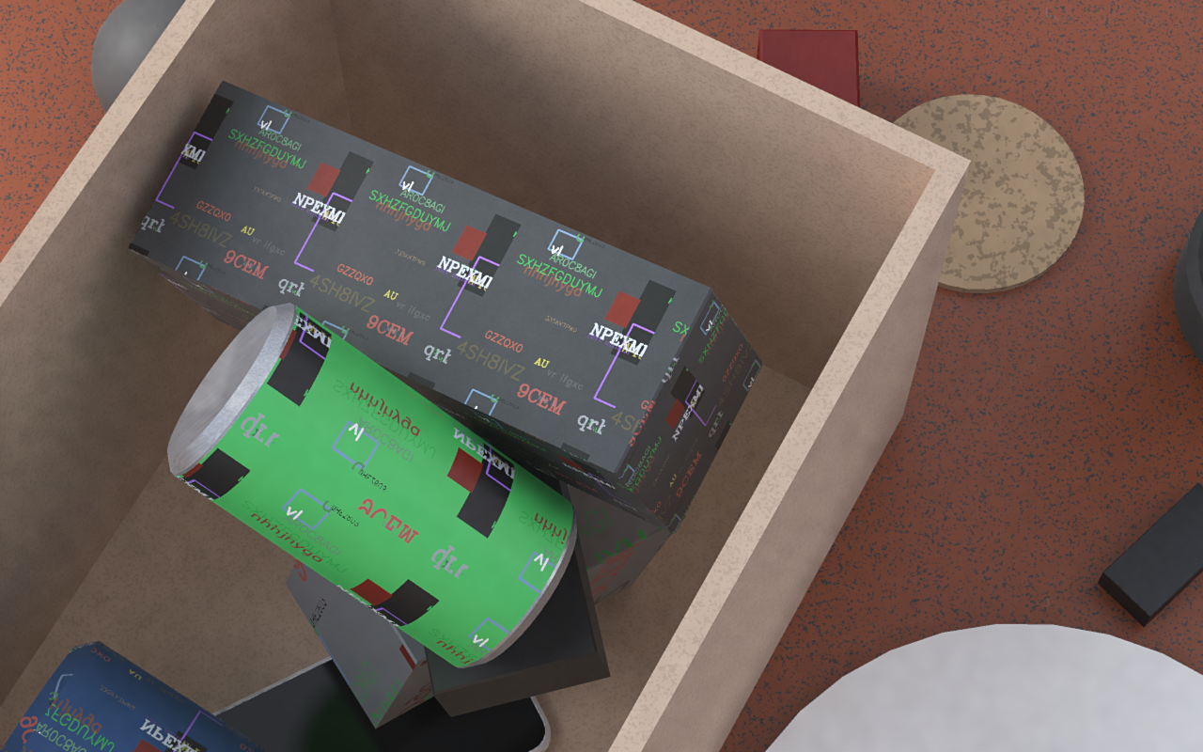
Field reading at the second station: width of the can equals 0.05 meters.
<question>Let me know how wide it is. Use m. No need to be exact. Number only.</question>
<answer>0.05</answer>
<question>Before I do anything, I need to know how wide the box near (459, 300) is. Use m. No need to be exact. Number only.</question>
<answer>0.05</answer>
